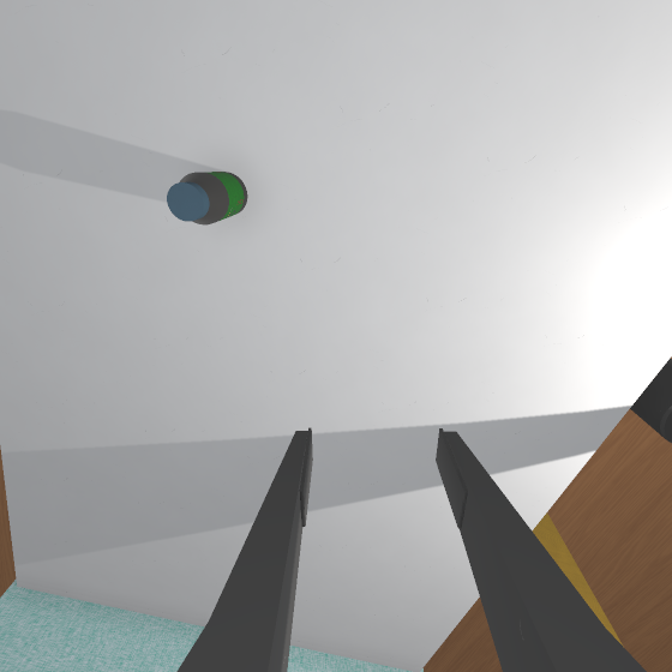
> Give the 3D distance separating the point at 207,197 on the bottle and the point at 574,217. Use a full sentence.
The point at 207,197 on the bottle and the point at 574,217 are 37 centimetres apart.
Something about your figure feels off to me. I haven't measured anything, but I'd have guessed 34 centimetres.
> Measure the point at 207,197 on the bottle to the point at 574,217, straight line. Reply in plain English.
Straight-line distance, the point at 207,197 on the bottle to the point at 574,217: 37 centimetres.
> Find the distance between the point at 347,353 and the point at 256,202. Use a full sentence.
The vector from the point at 347,353 to the point at 256,202 has a length of 21 centimetres.
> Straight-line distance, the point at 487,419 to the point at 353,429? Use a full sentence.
The vector from the point at 487,419 to the point at 353,429 has a length of 19 centimetres.
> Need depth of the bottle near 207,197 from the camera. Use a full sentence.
The bottle near 207,197 has a depth from the camera of 30 centimetres.
